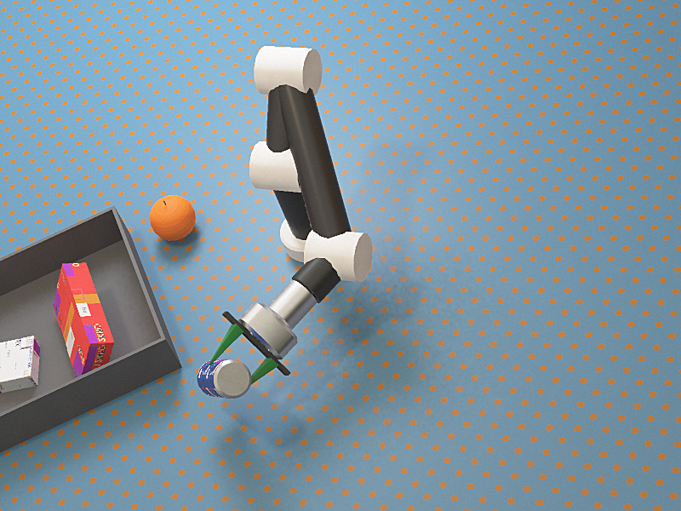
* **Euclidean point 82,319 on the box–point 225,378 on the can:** 1 foot
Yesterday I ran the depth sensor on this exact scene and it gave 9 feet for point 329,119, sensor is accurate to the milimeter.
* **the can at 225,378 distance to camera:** 7 feet
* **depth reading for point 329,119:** 9 feet
